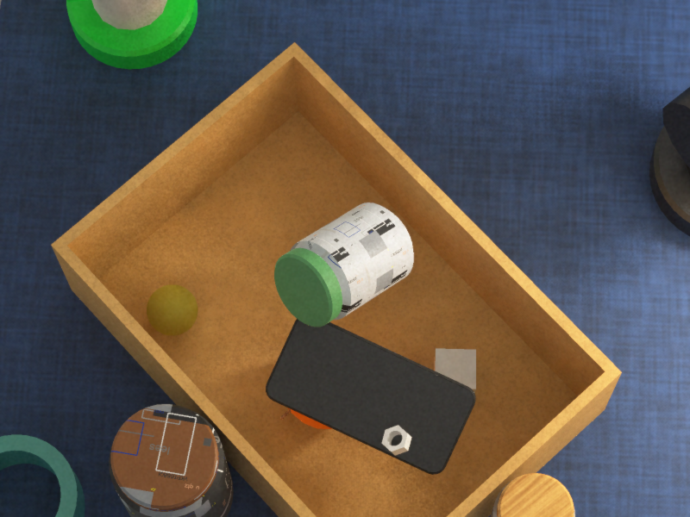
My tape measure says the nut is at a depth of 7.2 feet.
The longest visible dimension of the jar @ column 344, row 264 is 0.5 feet.
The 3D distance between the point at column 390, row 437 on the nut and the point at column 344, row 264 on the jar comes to 0.6 feet.
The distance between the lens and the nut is 7.2 feet.
